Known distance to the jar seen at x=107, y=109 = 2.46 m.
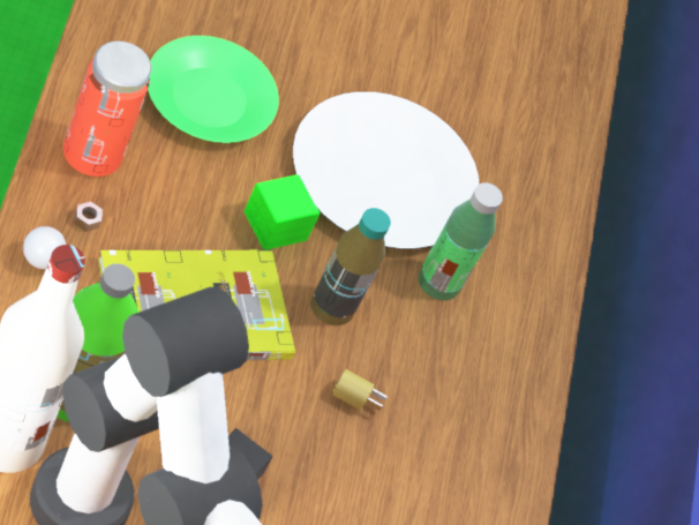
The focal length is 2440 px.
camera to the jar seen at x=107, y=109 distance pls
2.46 m
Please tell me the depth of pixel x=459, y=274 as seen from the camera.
roughly 2.56 m
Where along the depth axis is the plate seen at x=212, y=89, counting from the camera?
roughly 2.67 m
